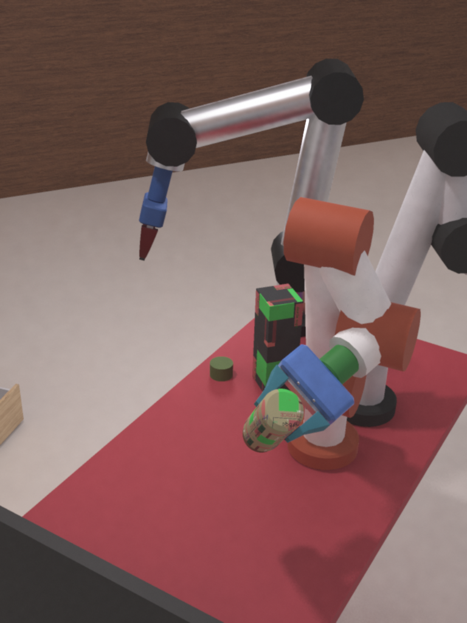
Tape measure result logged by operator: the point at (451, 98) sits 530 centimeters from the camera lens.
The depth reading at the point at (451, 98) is 530 centimeters.
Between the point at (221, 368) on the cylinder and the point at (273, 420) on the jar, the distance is 59.4 centimeters.
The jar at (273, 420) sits 109.8 centimeters from the camera.
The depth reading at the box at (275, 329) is 158.4 centimeters.
